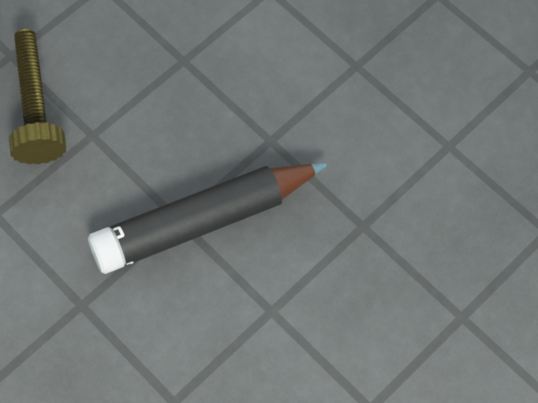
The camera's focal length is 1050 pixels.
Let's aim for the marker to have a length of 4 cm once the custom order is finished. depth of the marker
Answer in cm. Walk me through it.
Physical size: about 8.6 cm
Opposite edges: (93, 255), (325, 165)
Size in pixels = sqrt((325 - 93)^2 + (255 - 165)^2) = 249 px
Distance = focal length * physical size / size in pixels = 1050 * 8.6 / 249 = 36.3 cm
